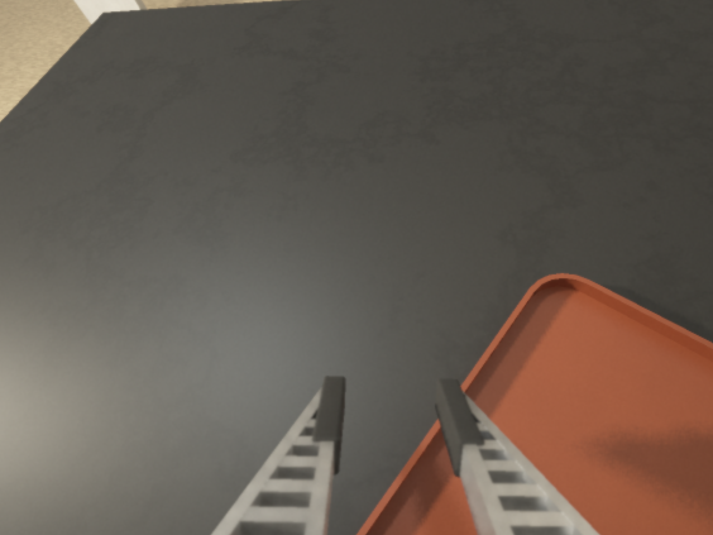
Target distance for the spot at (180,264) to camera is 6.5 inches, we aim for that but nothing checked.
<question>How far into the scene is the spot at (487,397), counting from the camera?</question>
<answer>6.2 inches</answer>
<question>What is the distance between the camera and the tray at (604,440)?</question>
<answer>5.6 inches</answer>
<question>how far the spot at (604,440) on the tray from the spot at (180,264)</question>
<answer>8.7 inches</answer>
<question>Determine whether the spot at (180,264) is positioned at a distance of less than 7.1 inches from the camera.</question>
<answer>no</answer>
